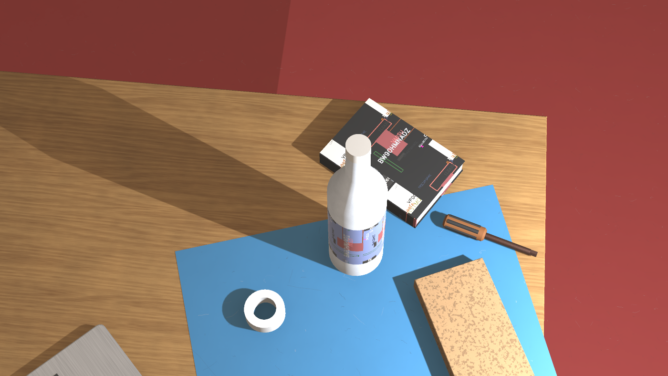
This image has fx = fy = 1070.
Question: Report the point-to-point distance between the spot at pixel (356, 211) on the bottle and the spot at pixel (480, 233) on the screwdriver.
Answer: Just about 25cm.

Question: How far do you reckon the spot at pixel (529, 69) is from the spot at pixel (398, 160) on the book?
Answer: I'd say 119cm.

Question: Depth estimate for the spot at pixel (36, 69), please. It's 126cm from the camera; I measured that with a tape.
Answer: You said it's 126cm.

